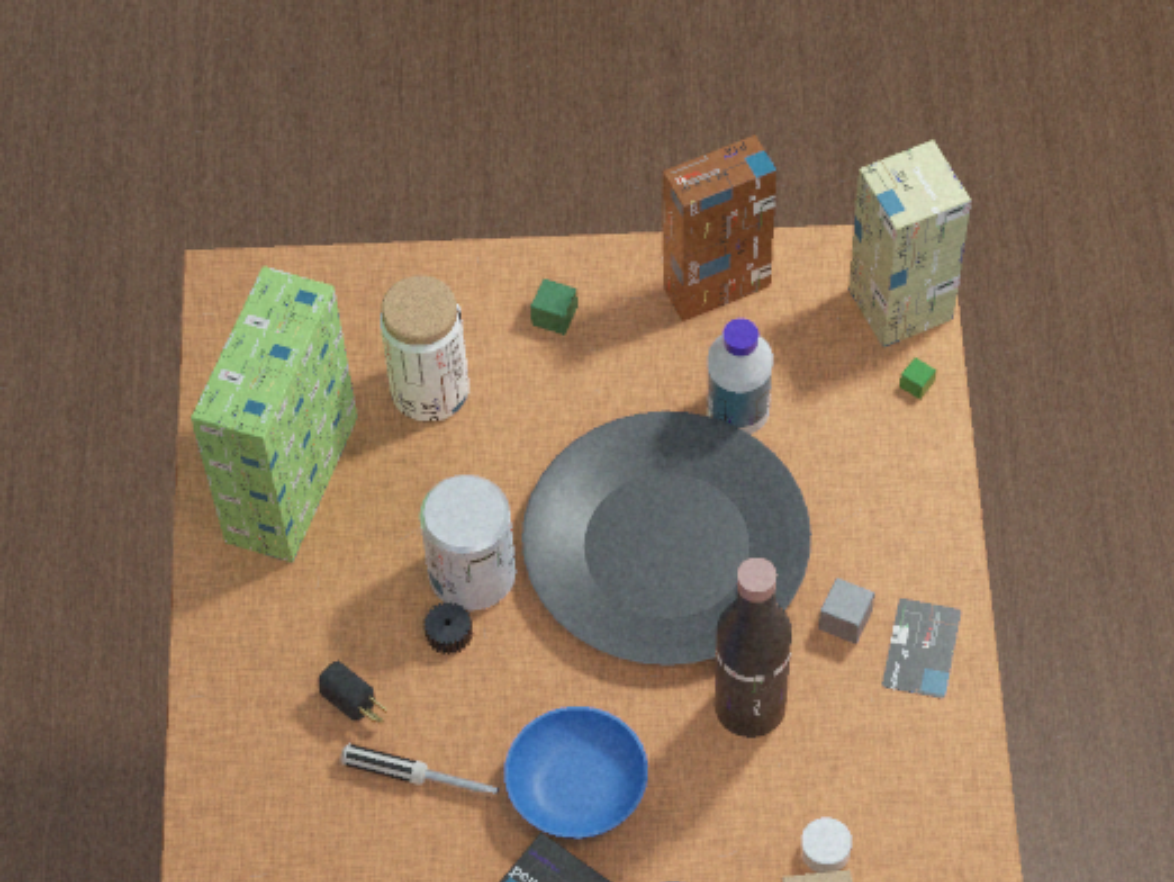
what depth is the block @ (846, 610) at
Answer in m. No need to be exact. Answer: approx. 2.5 m
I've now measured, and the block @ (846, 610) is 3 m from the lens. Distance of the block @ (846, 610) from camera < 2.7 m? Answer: no
